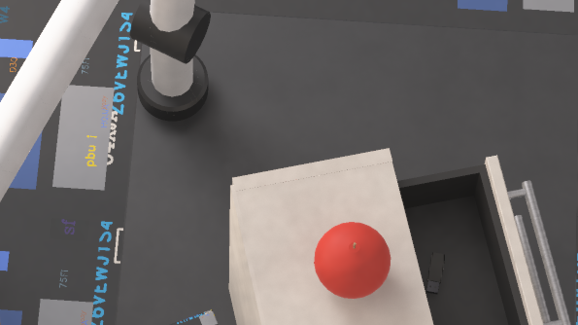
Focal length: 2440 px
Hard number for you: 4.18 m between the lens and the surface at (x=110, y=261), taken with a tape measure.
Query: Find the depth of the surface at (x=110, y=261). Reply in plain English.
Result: 4.18 m, going by the figure you gave.
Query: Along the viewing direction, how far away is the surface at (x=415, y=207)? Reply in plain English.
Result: Depth: 3.1 m.
